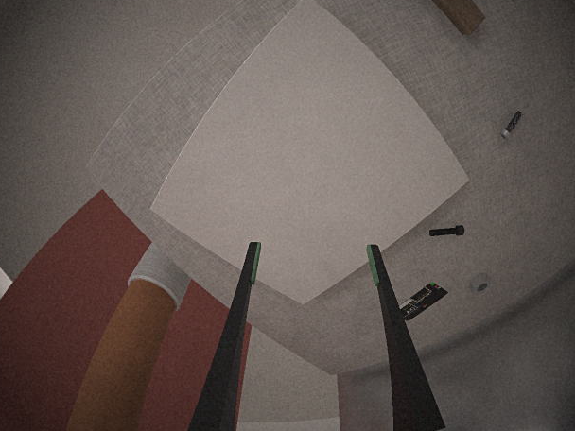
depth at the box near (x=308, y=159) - 19.2 centimeters
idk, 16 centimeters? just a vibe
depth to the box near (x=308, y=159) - 19.2 centimeters
